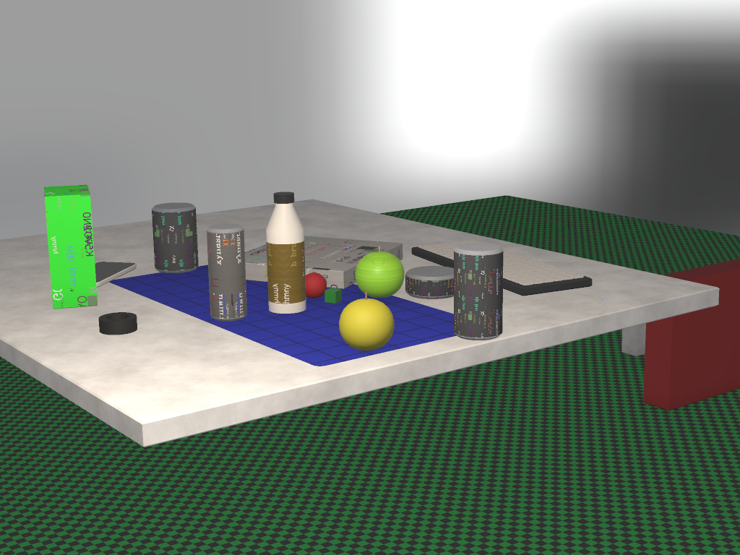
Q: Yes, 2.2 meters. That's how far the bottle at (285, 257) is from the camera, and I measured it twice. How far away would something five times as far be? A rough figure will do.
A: 11 meters
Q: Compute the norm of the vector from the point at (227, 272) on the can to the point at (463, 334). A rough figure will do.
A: Approximately 0.4 meters
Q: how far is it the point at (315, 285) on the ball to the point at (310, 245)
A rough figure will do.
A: Approximately 0.4 meters
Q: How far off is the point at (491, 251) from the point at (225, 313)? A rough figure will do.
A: Approximately 0.5 meters
